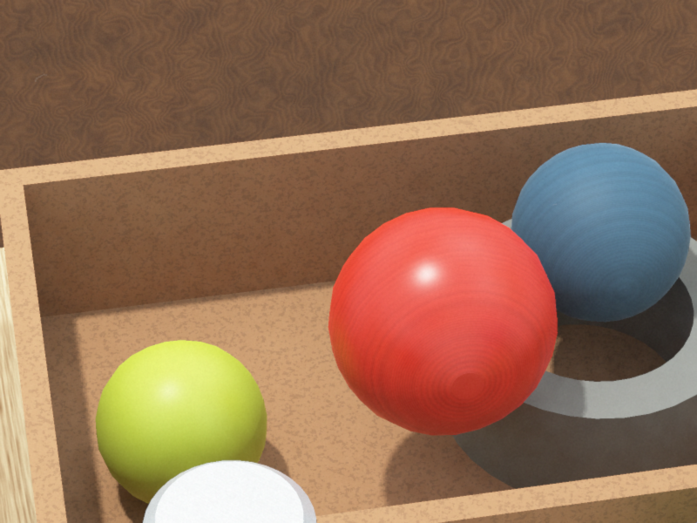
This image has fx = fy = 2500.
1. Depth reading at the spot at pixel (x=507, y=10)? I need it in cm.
It's 146 centimeters away.
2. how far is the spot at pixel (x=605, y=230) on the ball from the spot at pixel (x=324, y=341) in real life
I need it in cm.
I get 14 centimeters.
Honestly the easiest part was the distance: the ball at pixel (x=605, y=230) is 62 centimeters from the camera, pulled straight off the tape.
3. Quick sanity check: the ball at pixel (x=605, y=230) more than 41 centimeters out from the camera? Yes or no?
yes
